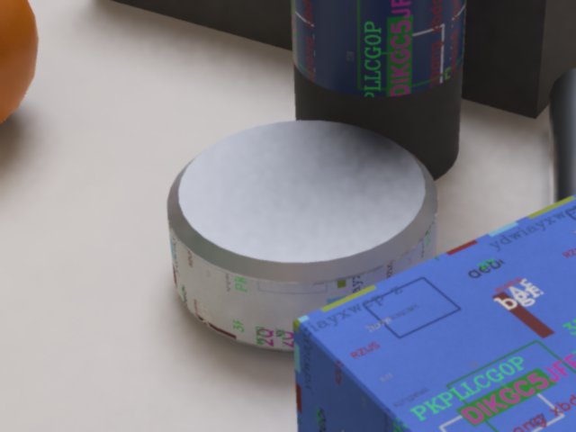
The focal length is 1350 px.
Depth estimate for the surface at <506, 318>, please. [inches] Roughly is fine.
12
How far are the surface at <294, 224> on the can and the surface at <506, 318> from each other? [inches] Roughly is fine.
4
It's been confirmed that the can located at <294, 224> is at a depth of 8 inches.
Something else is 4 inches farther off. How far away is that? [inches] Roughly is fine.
12
